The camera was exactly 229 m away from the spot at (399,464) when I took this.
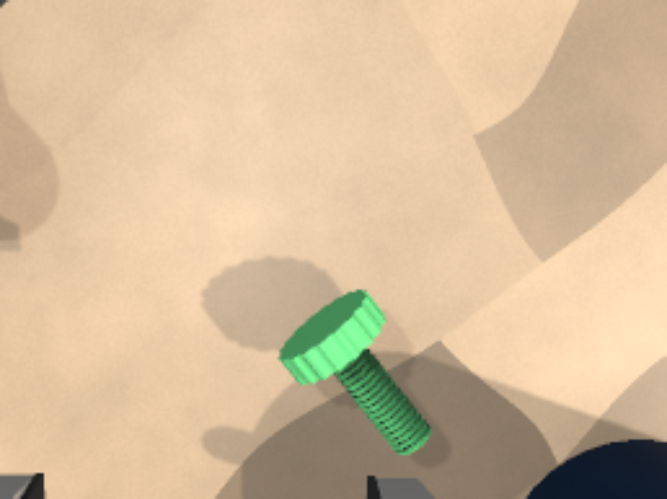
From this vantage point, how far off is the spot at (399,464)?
Roughly 229 mm. The 229 m figure must have the wrong number or unit.
